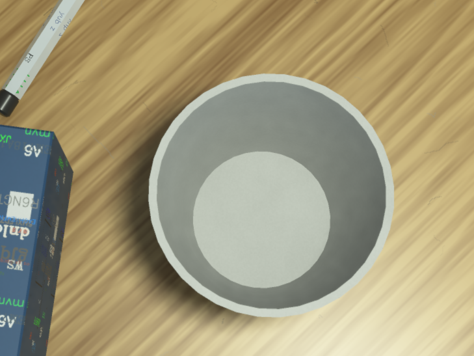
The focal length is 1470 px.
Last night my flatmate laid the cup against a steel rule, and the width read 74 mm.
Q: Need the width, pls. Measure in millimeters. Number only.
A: 74
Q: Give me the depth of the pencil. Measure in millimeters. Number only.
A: 512
